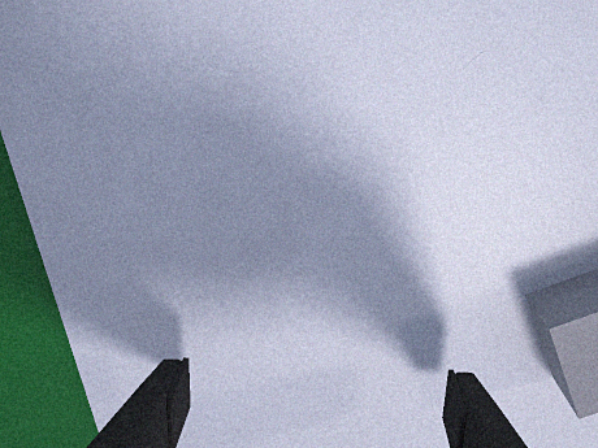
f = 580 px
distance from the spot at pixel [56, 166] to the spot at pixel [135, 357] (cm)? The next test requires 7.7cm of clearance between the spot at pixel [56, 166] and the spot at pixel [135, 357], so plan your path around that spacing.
about 6.4cm
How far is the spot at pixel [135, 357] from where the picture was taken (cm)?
about 18.6cm
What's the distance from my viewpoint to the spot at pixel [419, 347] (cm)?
about 18.2cm
